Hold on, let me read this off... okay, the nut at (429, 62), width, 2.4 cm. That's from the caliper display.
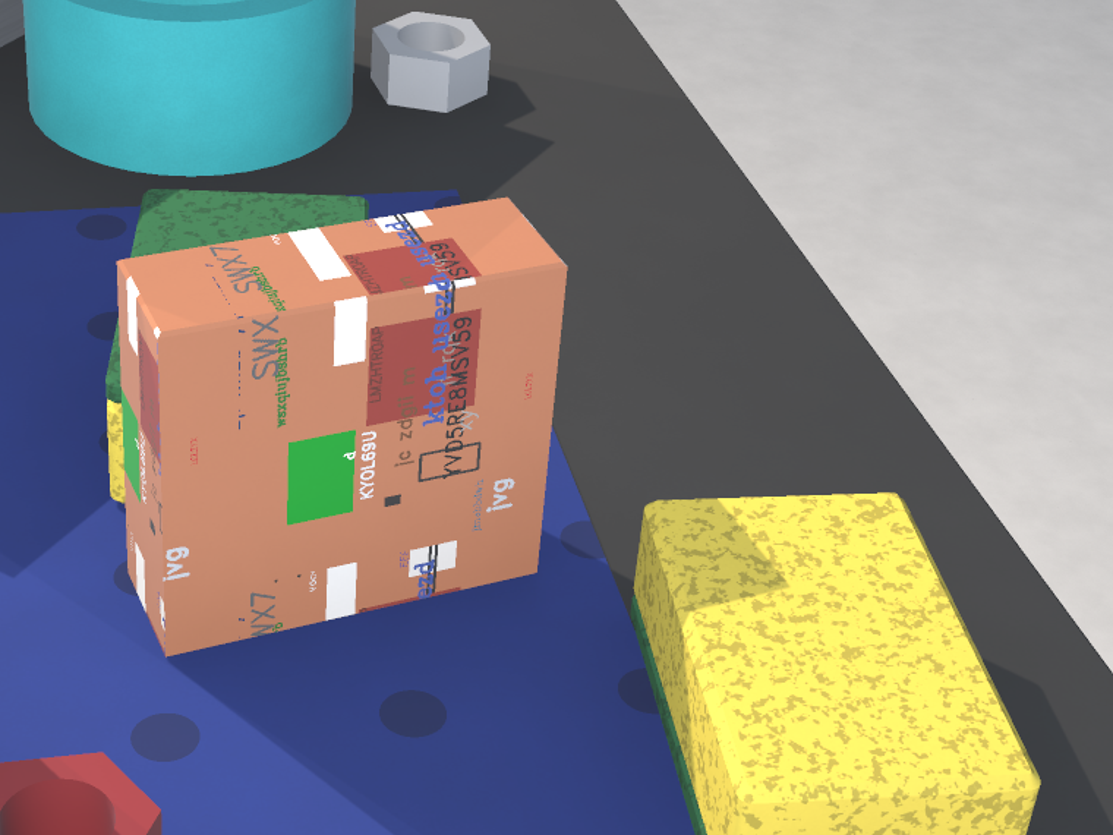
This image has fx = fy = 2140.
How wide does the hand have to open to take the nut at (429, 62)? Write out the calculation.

Real size = 2.4 cm (given)
So the width is 2.4 cm.
